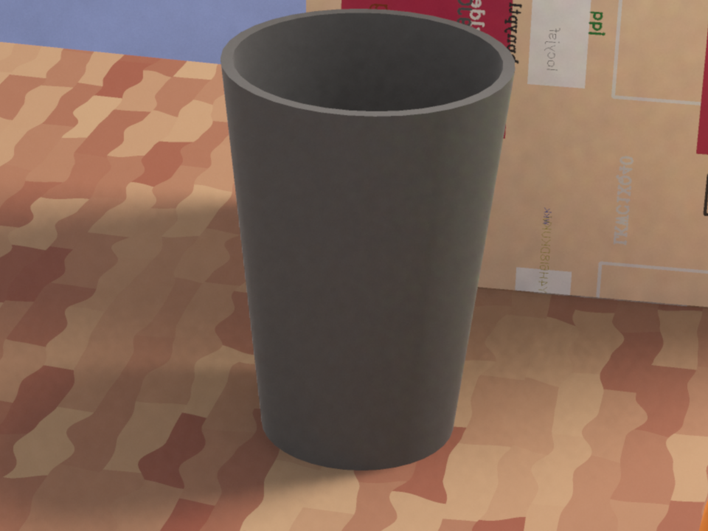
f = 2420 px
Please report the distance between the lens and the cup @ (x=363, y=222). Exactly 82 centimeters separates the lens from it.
82 centimeters.
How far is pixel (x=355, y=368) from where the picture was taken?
85 centimeters.
